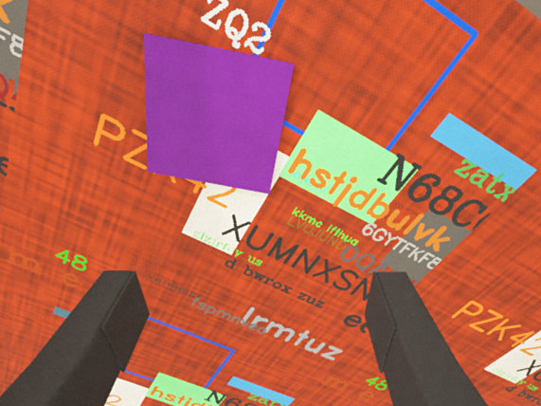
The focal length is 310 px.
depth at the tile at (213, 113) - 19.1 centimetres
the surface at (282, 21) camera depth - 16.7 centimetres
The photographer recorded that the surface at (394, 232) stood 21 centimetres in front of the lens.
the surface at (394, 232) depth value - 21 centimetres
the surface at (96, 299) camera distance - 7.3 centimetres
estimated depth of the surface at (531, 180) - 18.4 centimetres
